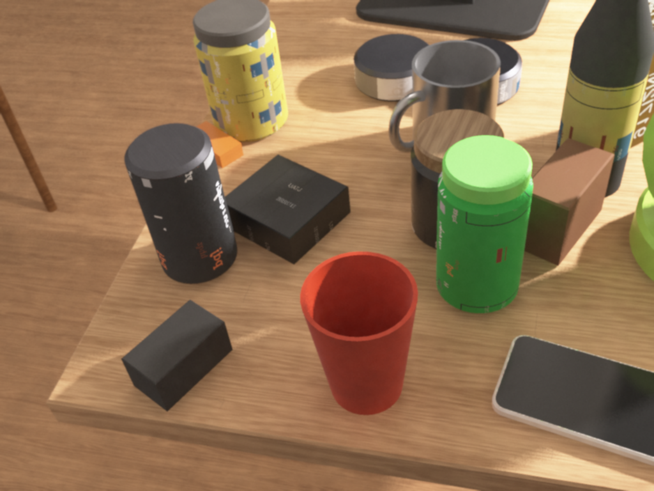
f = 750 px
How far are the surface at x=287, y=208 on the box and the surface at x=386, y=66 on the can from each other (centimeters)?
roughly 22.5 centimetres

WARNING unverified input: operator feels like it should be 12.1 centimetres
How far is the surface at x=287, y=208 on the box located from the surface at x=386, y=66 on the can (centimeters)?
roughly 22.5 centimetres

